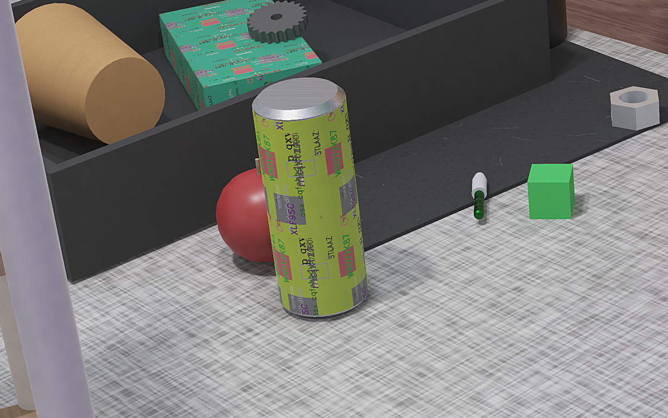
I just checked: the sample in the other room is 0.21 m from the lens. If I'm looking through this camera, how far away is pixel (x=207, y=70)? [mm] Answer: 1299 millimeters
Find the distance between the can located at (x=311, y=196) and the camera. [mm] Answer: 1005 millimeters
